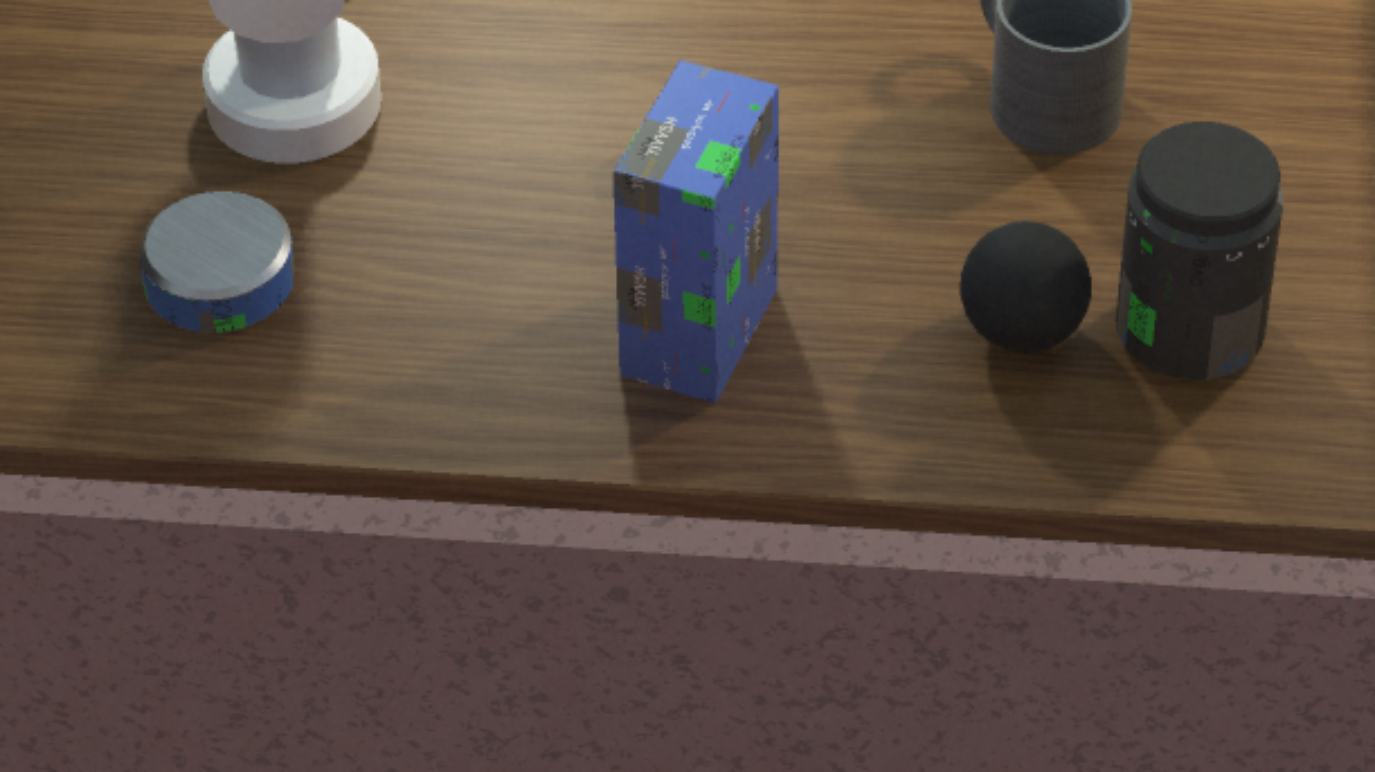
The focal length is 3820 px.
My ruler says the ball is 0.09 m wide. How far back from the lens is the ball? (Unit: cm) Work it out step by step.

True size ~ 9.0 cm (your figure)
Endpoints: (962, 286), (1090, 286)
Size in the image = 1090 - 962 = 128 px
Depth = focal length * true size / size in the image = 3820 * 9.0 / 128 = 268.6 cm
